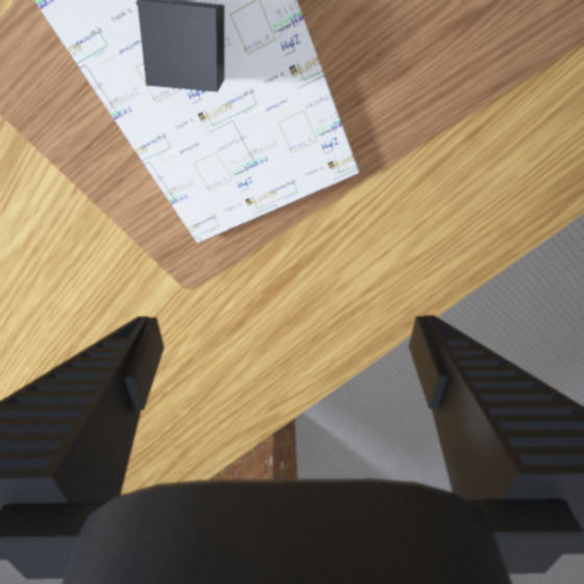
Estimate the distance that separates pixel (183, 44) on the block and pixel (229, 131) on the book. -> ~8.4 centimeters
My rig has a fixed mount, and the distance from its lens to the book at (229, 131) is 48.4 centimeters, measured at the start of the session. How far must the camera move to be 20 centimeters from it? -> 28.4 centimeters
